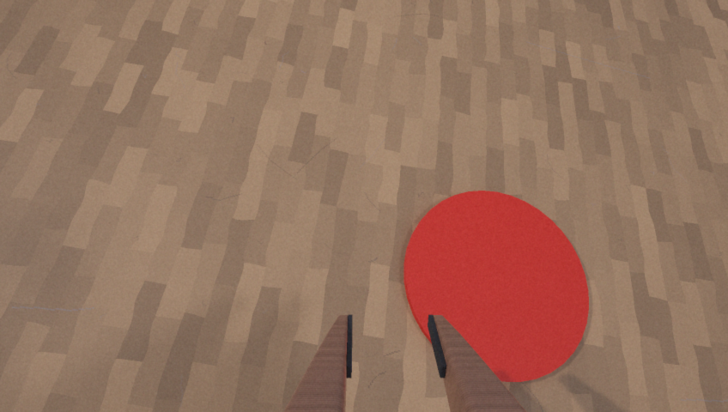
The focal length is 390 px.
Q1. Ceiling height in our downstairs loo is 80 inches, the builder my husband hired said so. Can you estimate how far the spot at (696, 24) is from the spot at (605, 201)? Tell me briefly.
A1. Between the spot at (605, 201) and the spot at (696, 24), the distance is 8 inches.

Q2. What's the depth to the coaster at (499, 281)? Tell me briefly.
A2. The depth of the coaster at (499, 281) is 8 inches.

